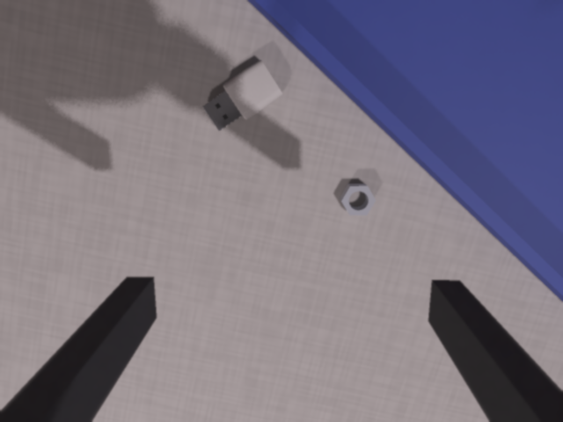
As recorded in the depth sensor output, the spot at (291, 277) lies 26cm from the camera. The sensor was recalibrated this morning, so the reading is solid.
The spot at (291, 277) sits 26cm from the camera.
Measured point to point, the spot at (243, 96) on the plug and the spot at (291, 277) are 10.5cm apart.
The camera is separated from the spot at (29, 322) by 26.7cm.
